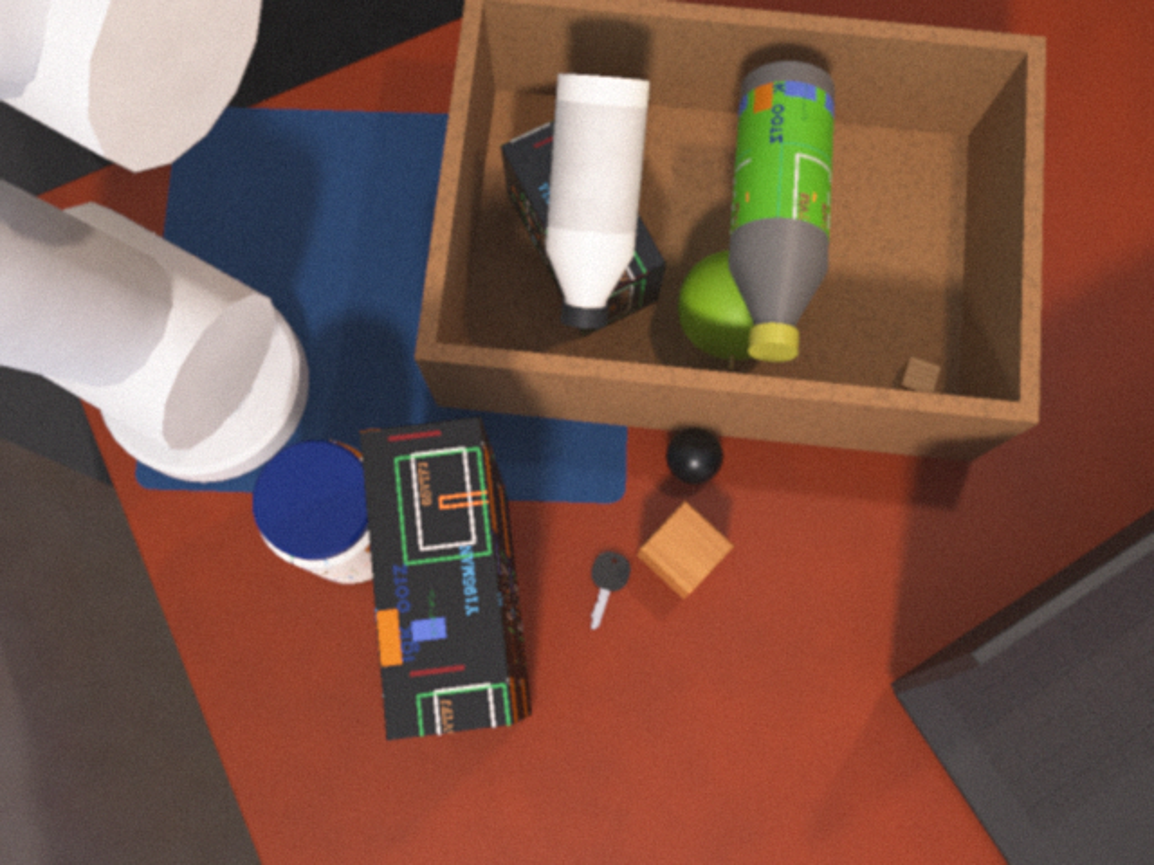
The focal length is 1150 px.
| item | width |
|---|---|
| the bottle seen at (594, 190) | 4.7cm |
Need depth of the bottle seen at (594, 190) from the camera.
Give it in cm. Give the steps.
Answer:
Physical size = 4.7 cm (from the question)
Opposite edges: (550, 198), (638, 206)
Size in the image = √((638 - 550)² + (206 - 198)²) = 88 px
Distance = focal length × physical size / size in the image = 1150 × 4.7 / 88 = 61.4 cm
